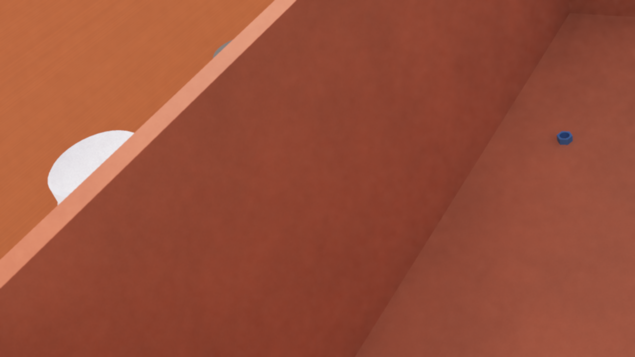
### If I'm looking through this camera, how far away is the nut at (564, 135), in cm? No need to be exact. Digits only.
58

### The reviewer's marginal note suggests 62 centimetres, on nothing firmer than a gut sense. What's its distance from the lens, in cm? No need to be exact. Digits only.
58

